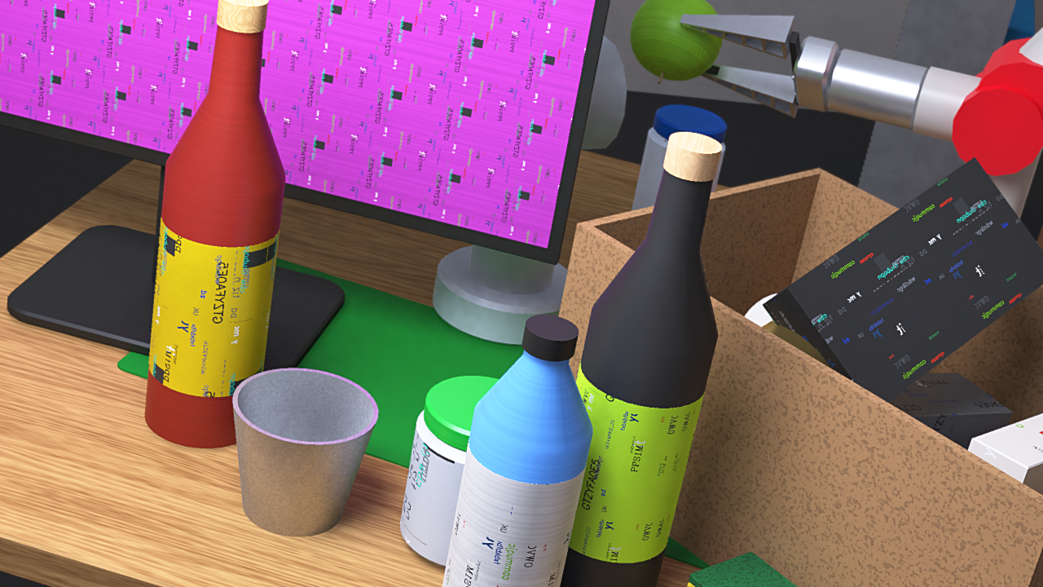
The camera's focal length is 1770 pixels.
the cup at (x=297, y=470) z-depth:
107.7 cm.
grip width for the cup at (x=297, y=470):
8 cm.
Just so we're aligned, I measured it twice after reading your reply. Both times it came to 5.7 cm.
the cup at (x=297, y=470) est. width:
5.7 cm.
